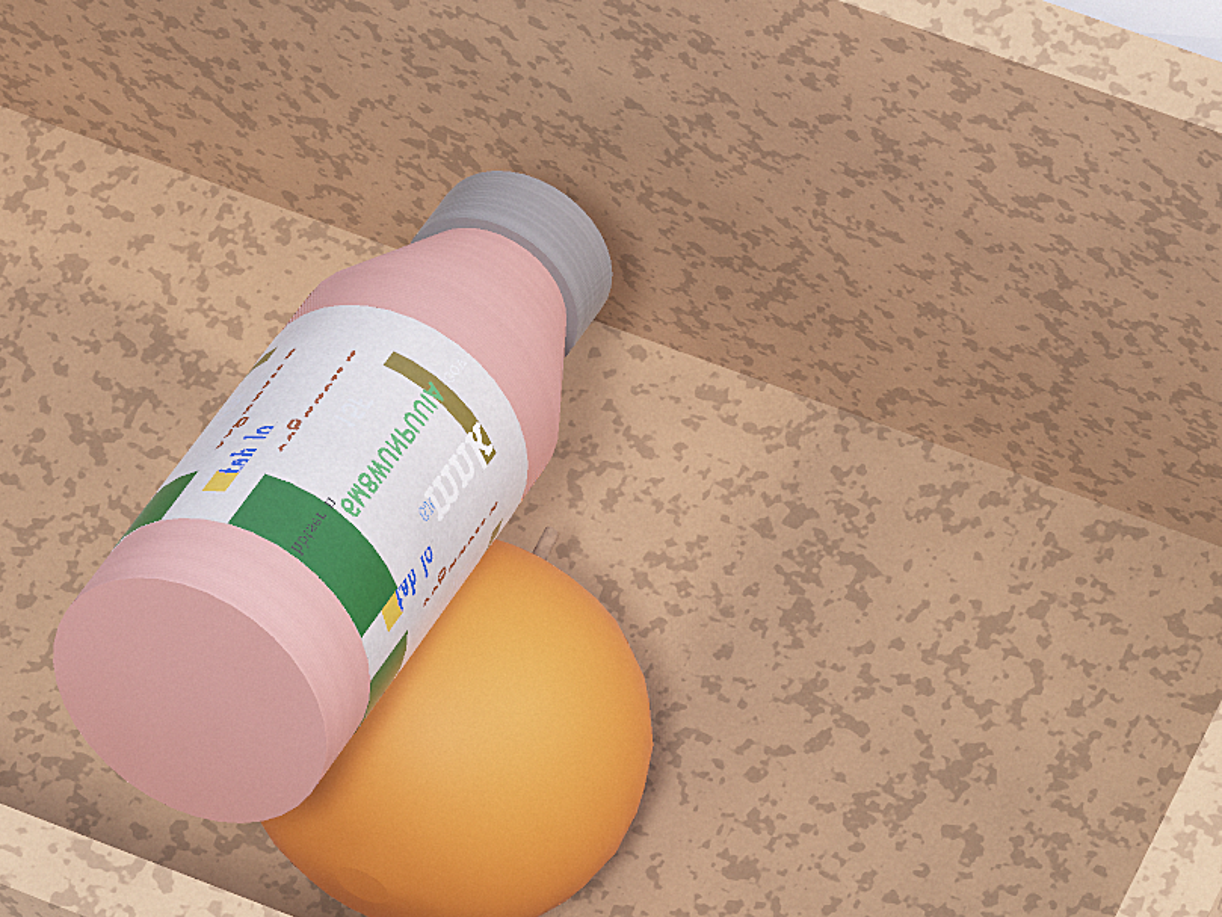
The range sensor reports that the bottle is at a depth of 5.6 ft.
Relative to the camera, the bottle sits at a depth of 5.6 ft.
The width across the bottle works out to 0.2 ft.
